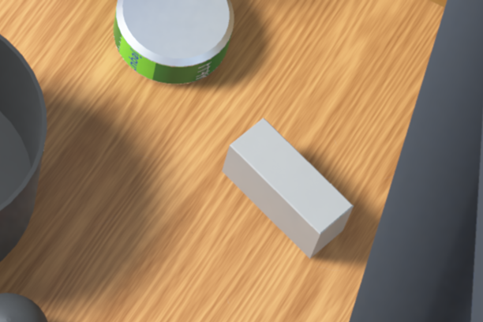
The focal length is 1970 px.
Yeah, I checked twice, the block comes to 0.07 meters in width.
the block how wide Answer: Based on your figure, 0.07 meters.
